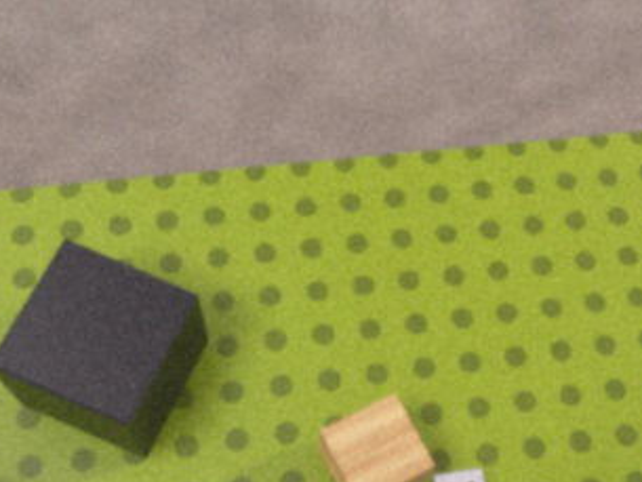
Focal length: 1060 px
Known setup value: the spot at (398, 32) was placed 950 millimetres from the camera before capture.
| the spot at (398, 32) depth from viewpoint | 950 millimetres |
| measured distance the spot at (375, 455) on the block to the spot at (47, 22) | 664 millimetres |
